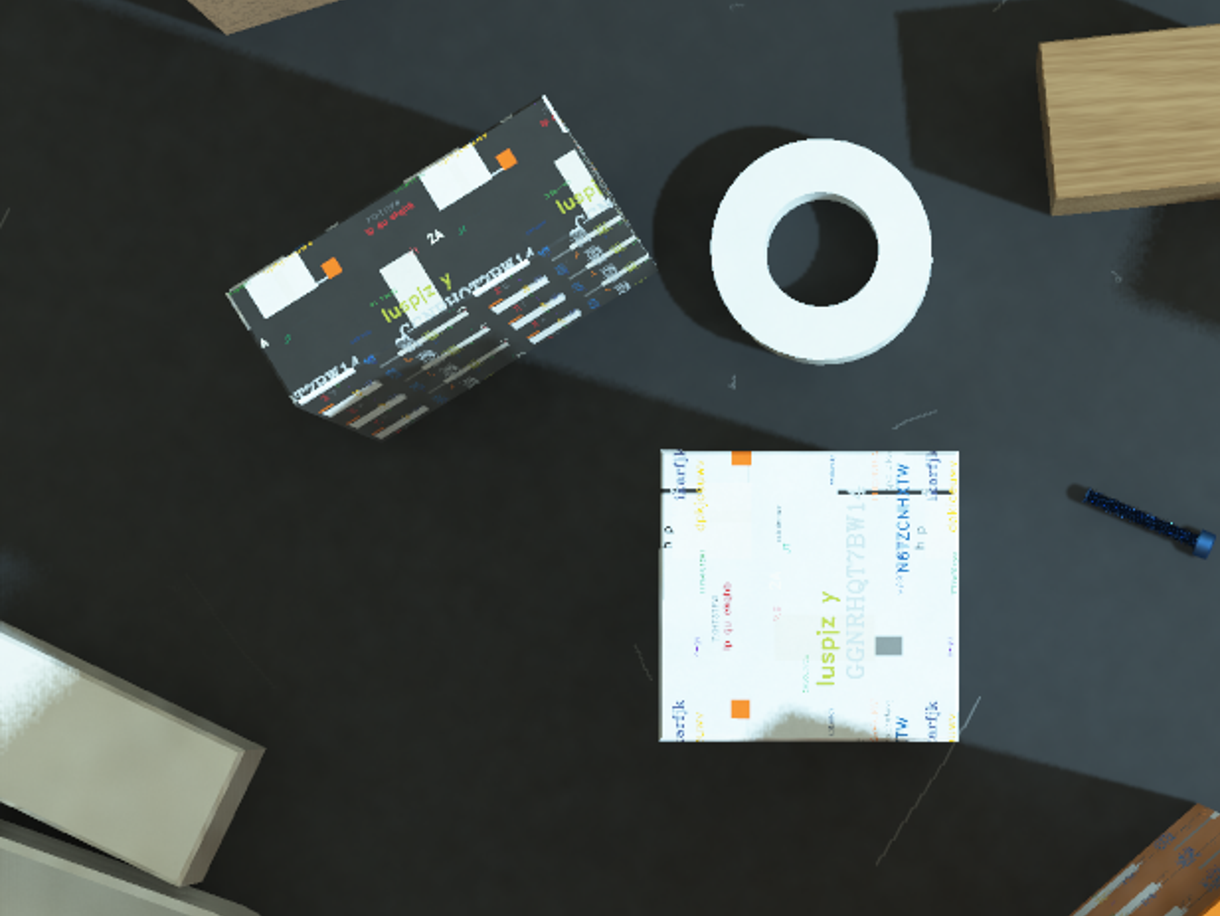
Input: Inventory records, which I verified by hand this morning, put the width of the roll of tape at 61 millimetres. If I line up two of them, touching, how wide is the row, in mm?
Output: 122 millimetres.
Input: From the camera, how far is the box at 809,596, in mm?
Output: About 1049 millimetres.
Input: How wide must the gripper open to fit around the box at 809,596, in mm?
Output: About 71 millimetres.
